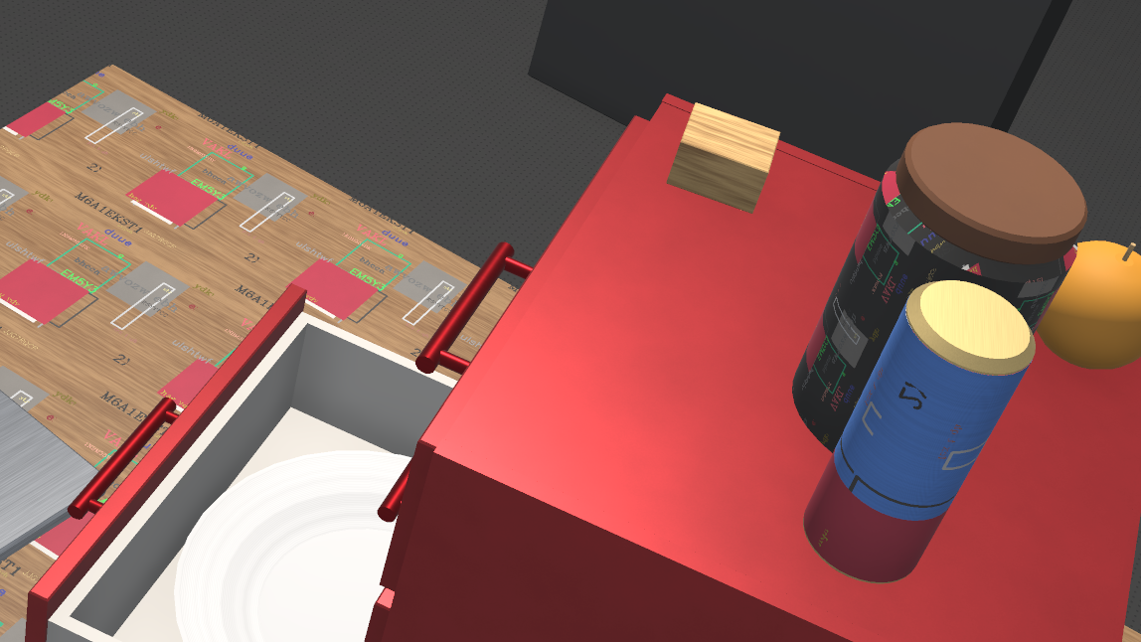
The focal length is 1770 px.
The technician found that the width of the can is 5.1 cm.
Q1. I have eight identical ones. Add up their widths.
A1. 40.8 cm

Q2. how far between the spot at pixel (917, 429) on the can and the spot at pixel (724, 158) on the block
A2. roughly 26.5 cm

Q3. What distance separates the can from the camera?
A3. roughly 69.3 cm

